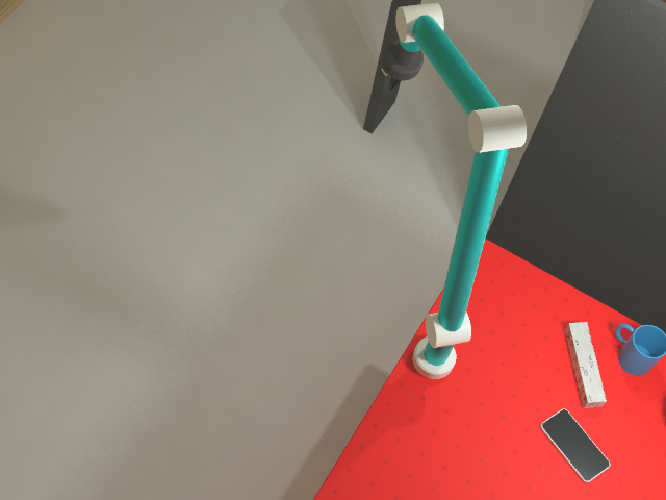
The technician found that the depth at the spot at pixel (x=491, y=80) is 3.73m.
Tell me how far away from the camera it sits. 3.73m.
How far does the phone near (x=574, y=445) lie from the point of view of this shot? 2.39m.
